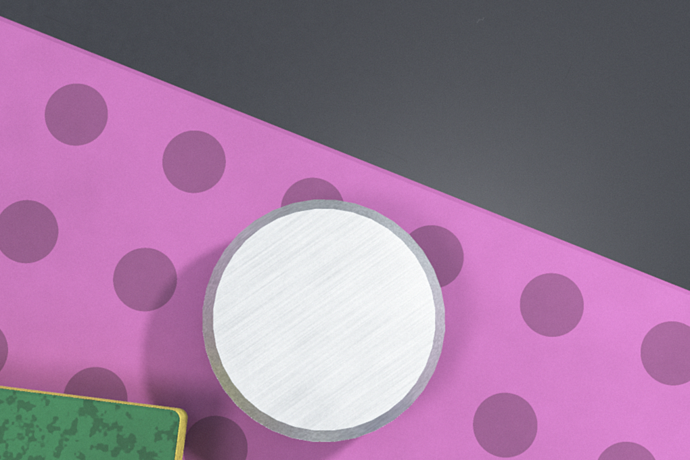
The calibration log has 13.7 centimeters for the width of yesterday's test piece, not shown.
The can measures 8.4 centimeters across.
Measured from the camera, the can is 39.7 centimeters away.
